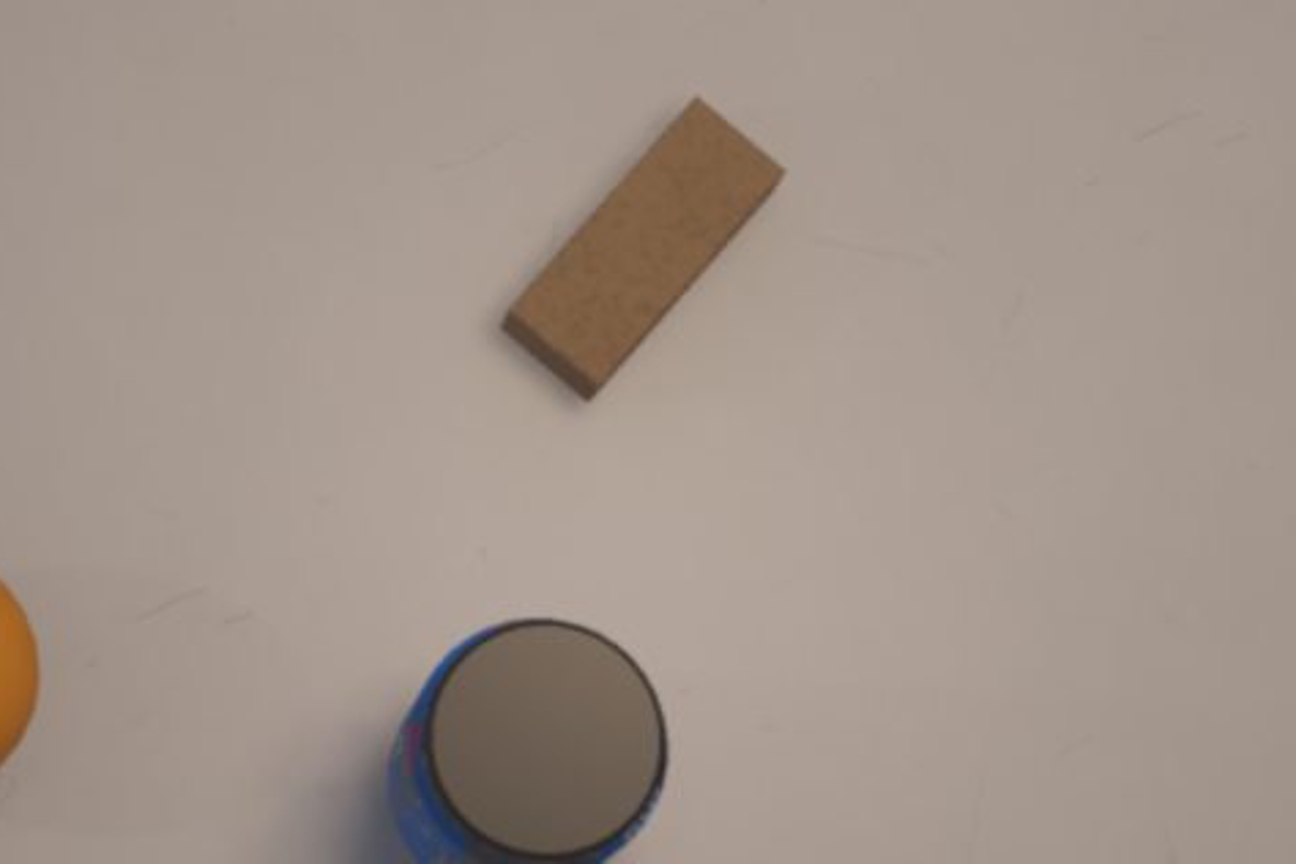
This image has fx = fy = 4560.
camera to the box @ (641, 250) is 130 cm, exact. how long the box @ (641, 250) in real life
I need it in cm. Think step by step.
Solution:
Depth = 130.0 cm (your figure)
Edge pixels: (543, 362), (741, 135)
Size in pixels = √((741 − 543)² + (362 − 135)²) = 301 px
Real size = depth × size in pixels / focal length = 130.0 × 301 / 4560 = 8.6 cm
